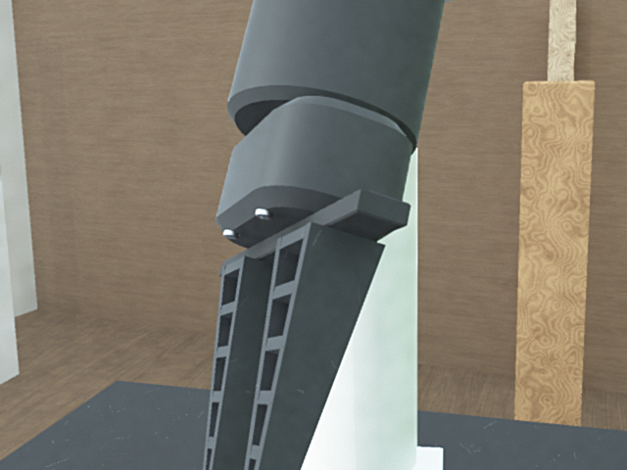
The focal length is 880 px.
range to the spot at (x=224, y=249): 434.8 cm
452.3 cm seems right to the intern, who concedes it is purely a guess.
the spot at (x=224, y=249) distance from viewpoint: 434.8 cm
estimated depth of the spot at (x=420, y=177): 381.8 cm
